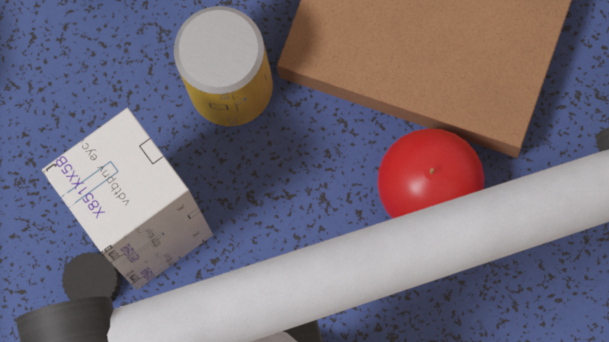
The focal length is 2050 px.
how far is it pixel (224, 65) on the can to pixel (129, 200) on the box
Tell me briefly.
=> The distance is about 148 mm.
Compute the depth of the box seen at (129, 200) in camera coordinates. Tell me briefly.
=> 1401 mm or so.
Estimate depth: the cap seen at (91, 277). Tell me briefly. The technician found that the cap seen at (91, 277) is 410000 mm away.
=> It looks closer to 1568 mm, so I'd double-check that 410000 mm.
